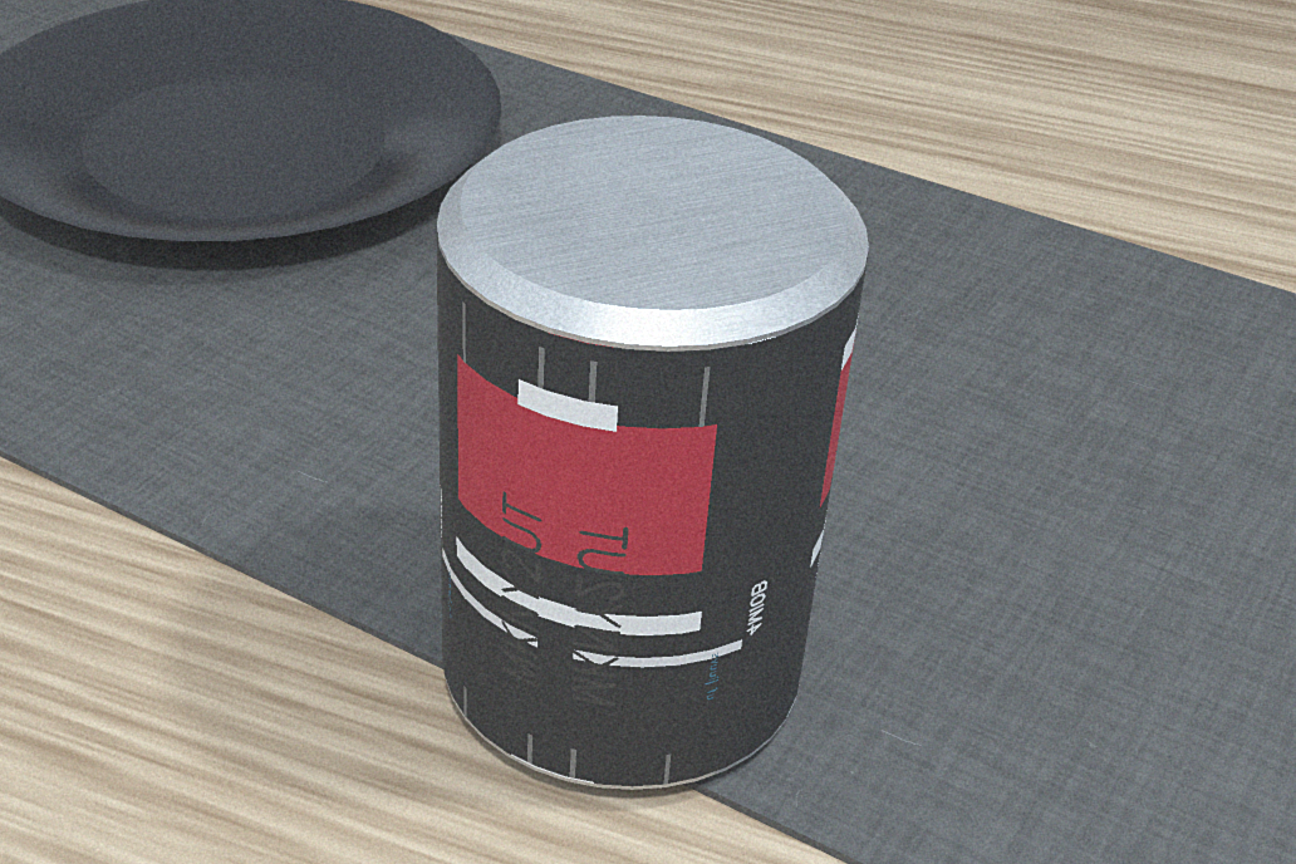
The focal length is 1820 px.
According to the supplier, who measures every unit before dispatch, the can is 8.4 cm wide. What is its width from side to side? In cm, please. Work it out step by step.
True size ≈ 8.4 cm (your figure)
There's nothing to calculate: the width is 8.4 cm.
